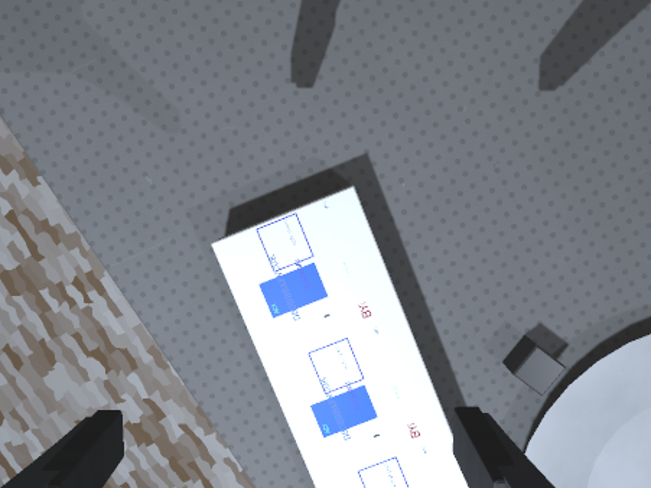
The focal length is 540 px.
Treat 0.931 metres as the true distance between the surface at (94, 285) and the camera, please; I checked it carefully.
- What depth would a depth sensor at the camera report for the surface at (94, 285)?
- 0.931 metres
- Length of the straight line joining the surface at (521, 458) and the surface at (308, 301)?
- ~0.163 metres
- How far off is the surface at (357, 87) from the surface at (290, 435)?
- ~0.187 metres
